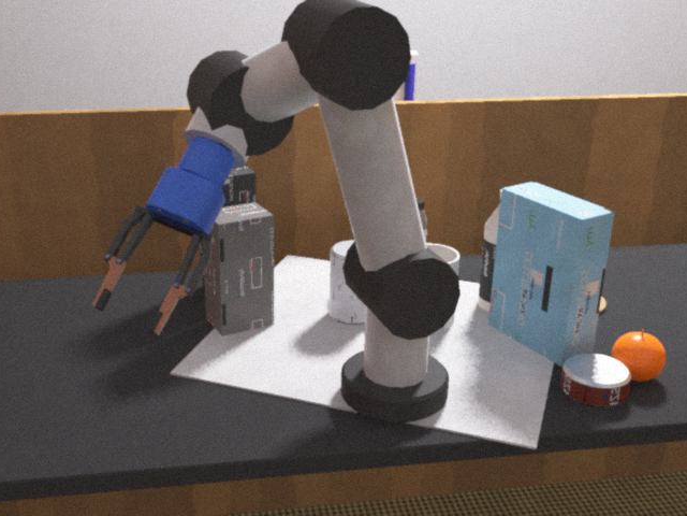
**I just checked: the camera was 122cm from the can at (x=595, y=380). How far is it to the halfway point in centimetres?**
61cm

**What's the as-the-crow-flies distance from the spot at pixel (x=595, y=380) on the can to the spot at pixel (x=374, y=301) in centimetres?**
34.9cm

